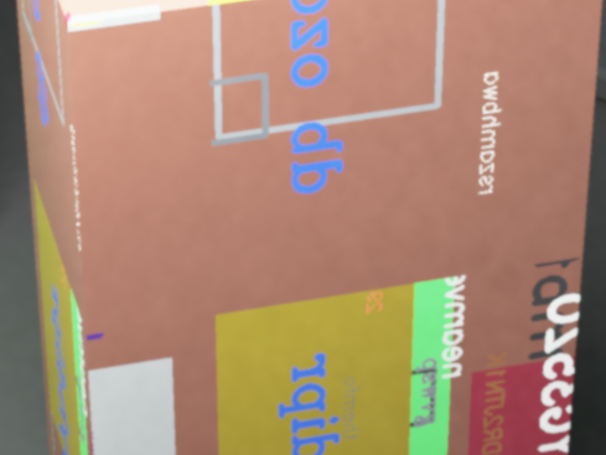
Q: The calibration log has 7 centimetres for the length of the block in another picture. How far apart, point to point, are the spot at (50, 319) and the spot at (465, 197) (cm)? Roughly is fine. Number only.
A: 10
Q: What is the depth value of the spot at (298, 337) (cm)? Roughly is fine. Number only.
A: 50
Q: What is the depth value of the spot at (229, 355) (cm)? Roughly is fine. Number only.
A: 50
